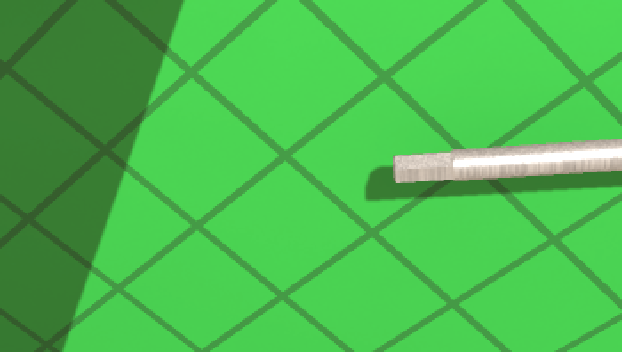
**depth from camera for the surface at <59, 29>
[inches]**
6.9in.

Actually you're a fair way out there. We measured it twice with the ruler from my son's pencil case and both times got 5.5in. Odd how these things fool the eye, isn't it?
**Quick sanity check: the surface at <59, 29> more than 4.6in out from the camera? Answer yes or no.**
Yes.

